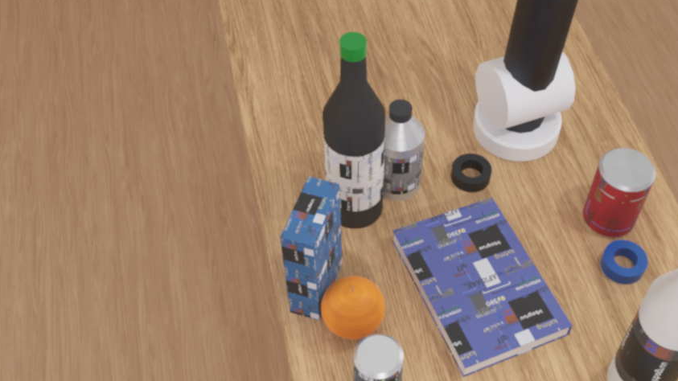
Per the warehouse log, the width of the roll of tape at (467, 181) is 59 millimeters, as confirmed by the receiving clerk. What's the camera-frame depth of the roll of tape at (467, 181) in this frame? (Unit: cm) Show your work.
Physical size = 5.9 cm (as stated)
Edges: (451, 169), (490, 176)
Size in the image = √((490 - 451)² + (176 - 169)²) = 40 px
Focal length ≈ 850 px
Distance = focal length × physical size / size in the image = 850 × 5.9 / 40 = 125.4 cm
